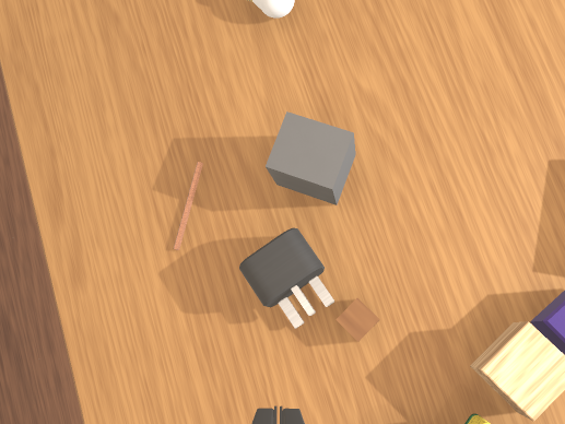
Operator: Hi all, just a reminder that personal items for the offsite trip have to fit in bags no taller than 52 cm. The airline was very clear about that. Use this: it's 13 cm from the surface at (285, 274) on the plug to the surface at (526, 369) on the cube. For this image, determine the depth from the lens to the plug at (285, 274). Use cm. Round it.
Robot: 32 cm.
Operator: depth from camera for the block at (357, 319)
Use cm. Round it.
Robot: 33 cm.
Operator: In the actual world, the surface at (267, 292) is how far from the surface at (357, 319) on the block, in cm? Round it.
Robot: 5 cm.
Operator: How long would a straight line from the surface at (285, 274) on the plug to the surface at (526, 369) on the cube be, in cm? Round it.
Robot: 13 cm.
